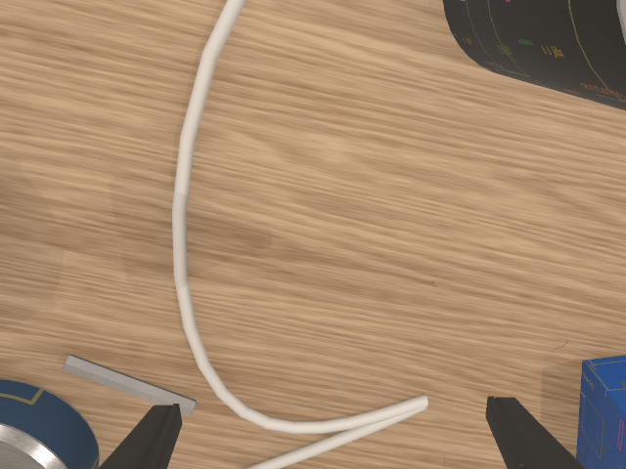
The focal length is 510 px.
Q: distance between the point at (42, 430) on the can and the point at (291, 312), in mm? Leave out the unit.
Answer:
124
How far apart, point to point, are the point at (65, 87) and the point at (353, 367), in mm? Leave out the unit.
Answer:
174
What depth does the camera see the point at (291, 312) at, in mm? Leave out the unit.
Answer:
236
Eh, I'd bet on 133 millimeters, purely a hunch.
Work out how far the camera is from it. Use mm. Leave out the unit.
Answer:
236
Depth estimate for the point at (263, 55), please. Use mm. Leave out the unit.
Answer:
193
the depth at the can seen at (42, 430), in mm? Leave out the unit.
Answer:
231
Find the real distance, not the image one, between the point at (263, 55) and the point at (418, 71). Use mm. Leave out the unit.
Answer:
59
